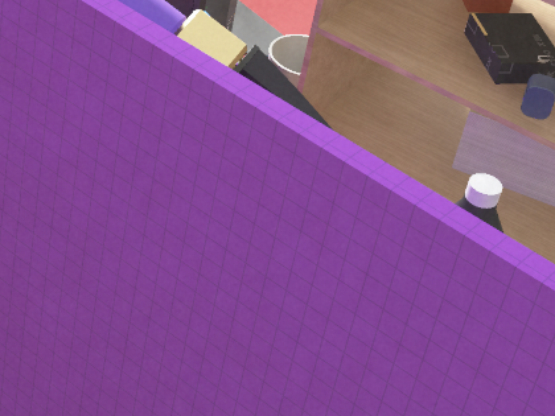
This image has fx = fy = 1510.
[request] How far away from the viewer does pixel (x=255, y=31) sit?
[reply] around 2.062 m
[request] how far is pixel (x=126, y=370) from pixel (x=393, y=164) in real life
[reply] around 0.567 m
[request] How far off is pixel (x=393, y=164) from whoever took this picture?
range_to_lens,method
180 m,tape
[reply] I think there's been a mix-up: it looks like 1.645 m, not 180 m.
